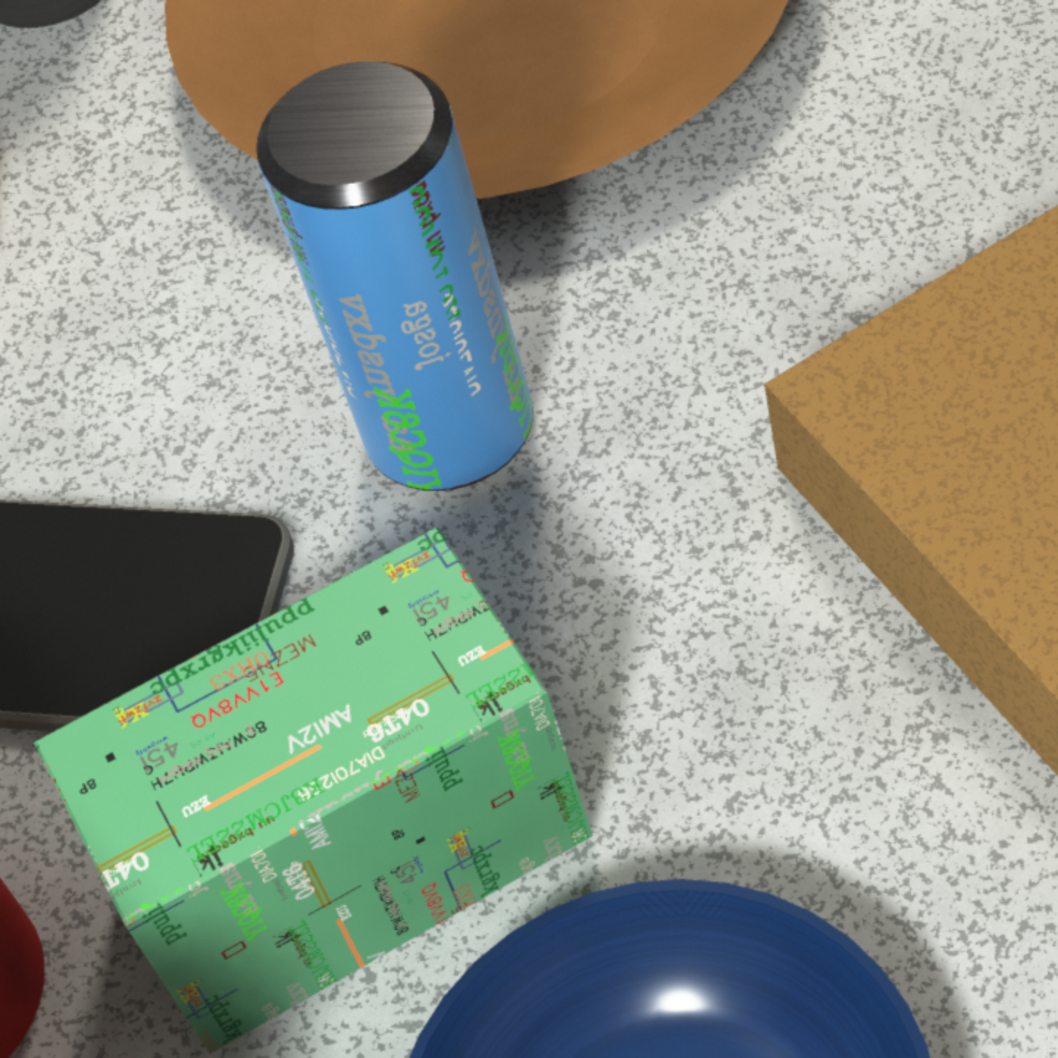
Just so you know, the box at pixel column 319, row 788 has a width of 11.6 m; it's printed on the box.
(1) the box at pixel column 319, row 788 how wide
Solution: I think there's been a mix-up: it looks like 11.6 centimeters, not 11.6 m.
